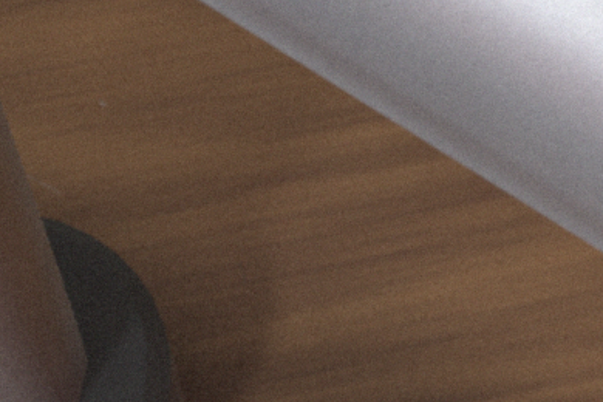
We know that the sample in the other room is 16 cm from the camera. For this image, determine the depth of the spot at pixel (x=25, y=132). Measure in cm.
50.7

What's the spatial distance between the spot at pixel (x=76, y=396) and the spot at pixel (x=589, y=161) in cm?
26.2

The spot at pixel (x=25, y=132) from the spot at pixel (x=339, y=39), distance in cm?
32.7

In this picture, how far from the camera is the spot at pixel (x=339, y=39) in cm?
18.6

